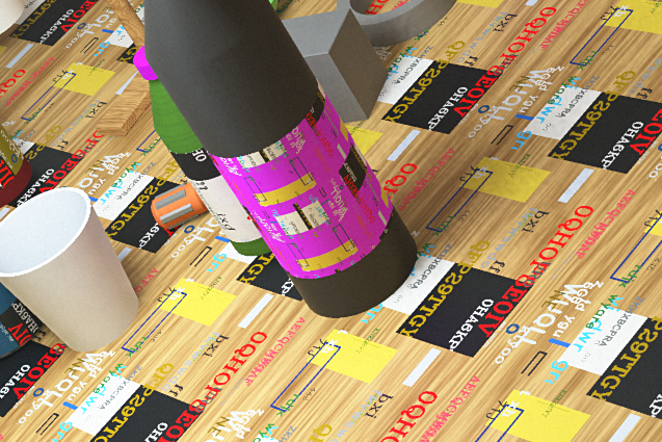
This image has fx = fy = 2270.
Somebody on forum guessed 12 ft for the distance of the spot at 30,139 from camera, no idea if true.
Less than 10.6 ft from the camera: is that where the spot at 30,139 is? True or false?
true
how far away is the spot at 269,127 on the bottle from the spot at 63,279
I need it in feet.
0.8
